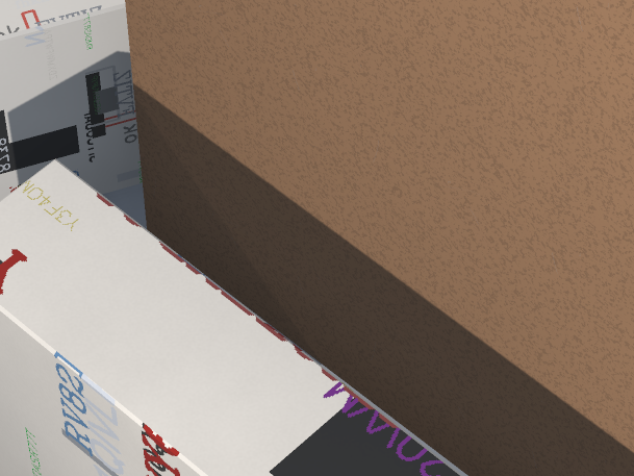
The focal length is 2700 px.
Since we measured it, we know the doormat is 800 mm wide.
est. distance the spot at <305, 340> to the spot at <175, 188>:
53 mm.
